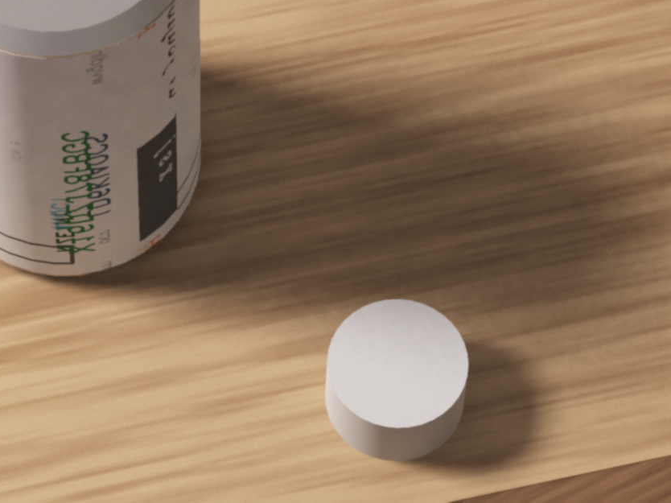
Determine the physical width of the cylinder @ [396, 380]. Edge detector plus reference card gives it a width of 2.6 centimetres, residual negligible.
2.6 centimetres
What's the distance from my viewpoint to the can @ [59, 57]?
79.4 centimetres
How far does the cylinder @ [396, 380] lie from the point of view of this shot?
84.9 centimetres
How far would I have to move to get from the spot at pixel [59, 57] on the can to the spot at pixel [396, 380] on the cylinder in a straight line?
10.2 centimetres
